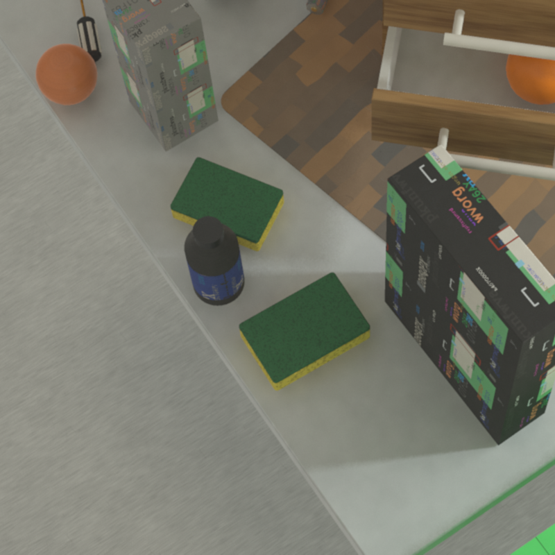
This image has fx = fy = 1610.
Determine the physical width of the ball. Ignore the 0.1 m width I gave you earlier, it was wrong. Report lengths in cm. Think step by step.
Distance ≈ 173.7 cm
Edges: (44, 52), (88, 96)
Size in the image = sqrt((88 - 44)^2 + (96 - 52)^2) = 62 px
Actual size = distance * size in the image / focal length = 173.7 * 62 / 1610 = 6.7 cm
